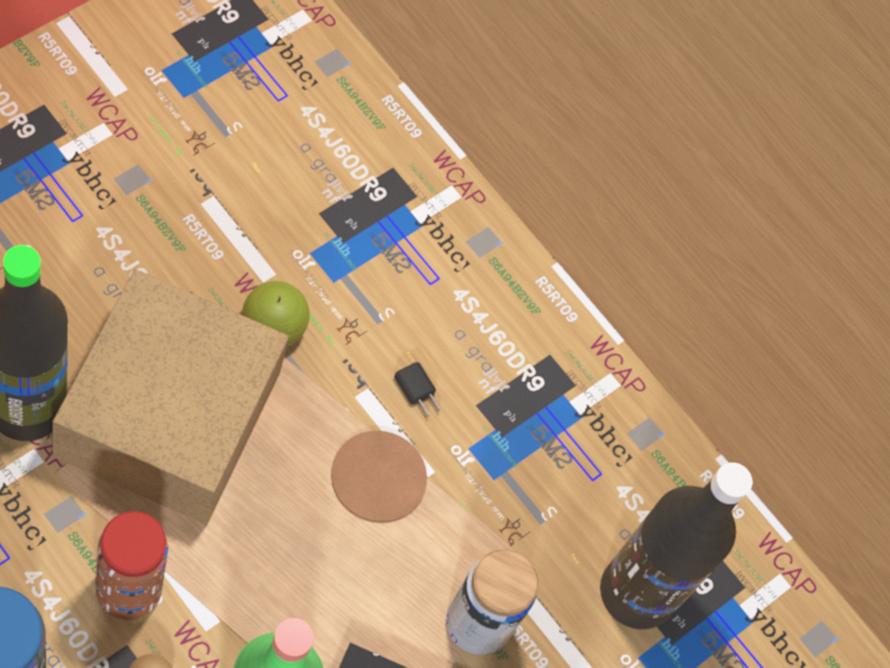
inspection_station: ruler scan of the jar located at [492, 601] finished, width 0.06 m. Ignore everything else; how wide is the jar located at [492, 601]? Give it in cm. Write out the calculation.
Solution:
Physical span ≈ 6.0 cm (from the question)
Answer: 6.0 cm
